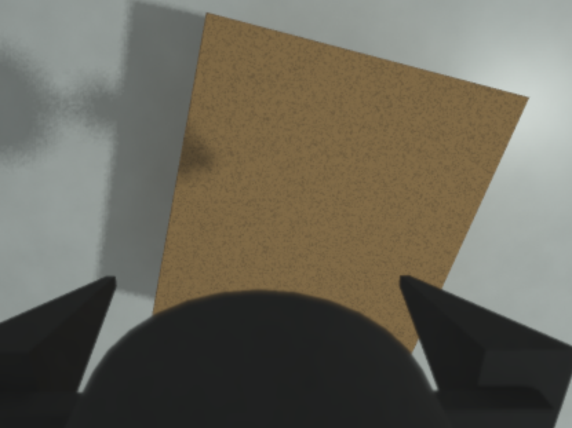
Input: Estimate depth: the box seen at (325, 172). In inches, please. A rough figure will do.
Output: 9 in
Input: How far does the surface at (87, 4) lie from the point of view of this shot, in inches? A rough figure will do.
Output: 11 in
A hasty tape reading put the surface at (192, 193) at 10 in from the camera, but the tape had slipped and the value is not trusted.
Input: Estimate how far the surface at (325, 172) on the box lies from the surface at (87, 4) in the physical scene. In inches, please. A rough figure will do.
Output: 8 in
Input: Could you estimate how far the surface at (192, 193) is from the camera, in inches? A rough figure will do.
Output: 9 in
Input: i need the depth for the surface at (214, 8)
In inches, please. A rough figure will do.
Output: 11 in
